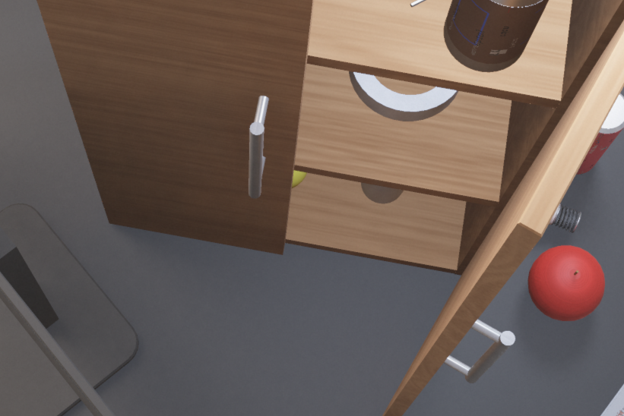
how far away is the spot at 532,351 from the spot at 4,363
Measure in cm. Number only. 56.1
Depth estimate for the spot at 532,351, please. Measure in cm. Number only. 135.4
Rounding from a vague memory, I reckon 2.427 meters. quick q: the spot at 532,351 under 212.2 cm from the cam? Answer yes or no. yes
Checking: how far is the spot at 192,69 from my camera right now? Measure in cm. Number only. 94.2
